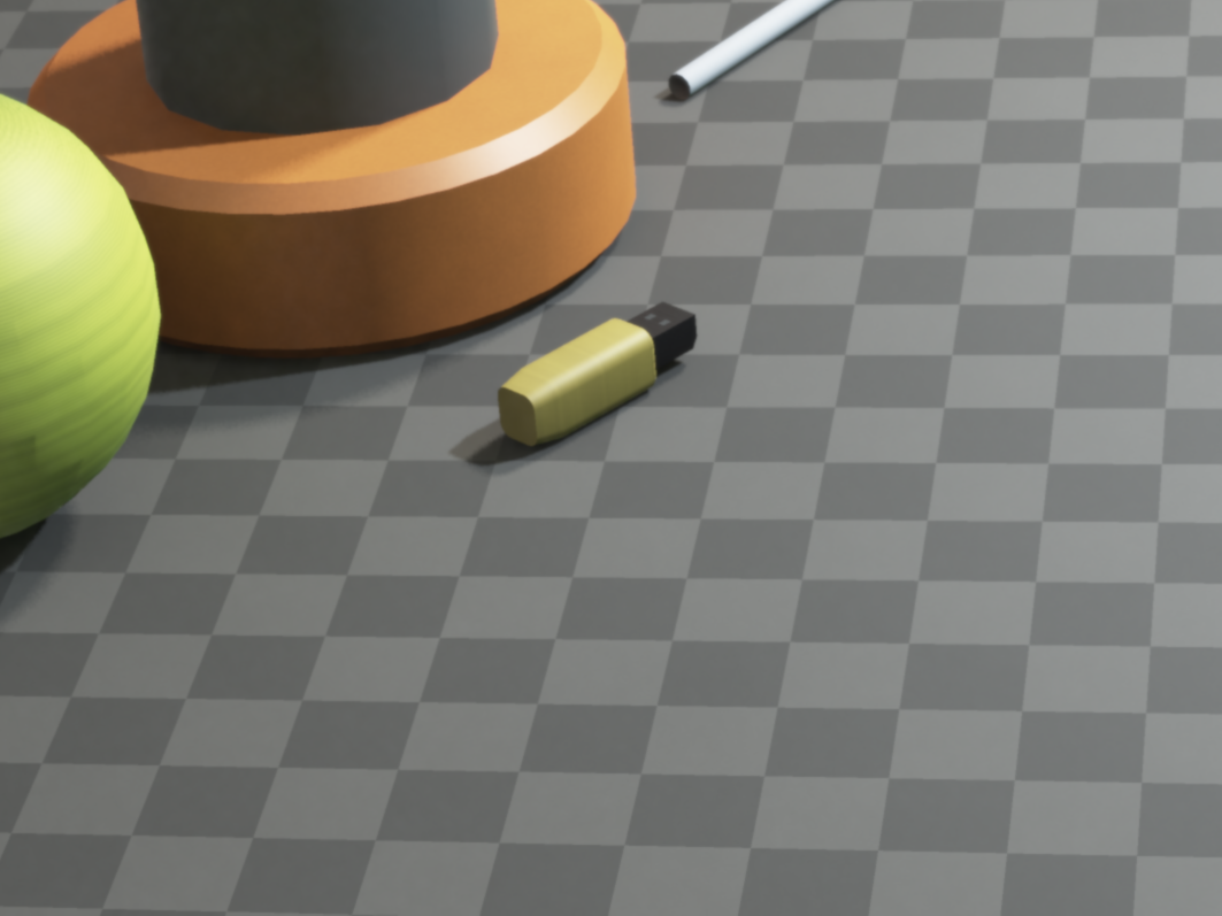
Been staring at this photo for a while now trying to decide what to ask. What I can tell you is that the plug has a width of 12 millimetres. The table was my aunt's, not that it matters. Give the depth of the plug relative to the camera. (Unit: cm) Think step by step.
True size ≈ 1.2 cm (your figure)
Opposite edges: (580, 337), (617, 405)
Size in the image = √((617 − 580)² + (405 − 337)²) = 77 px
Focal length ≈ 4490 px
Depth = focal length × true size ÷ size in the image = 4490 × 1.2 ÷ 77 = 70.0 cm
